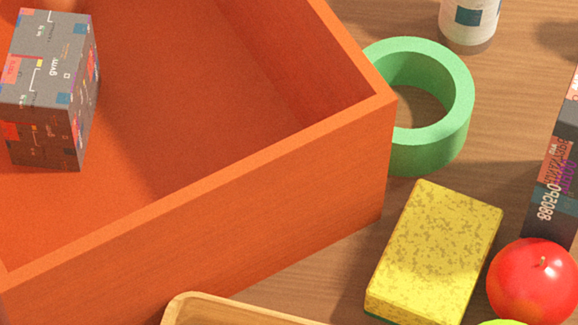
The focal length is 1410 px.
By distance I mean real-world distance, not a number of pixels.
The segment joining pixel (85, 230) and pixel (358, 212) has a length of 0.214 m.
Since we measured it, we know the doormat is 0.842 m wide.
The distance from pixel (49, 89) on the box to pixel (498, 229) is 0.36 m.
